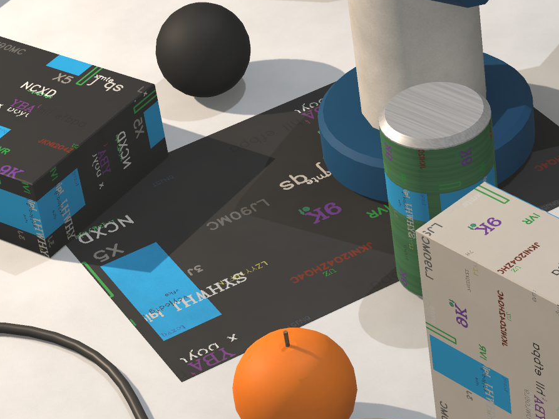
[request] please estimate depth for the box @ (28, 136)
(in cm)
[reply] About 138.1 cm from the camera.
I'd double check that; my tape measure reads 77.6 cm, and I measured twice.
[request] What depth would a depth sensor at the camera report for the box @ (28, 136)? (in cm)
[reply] That's 77.6 cm.
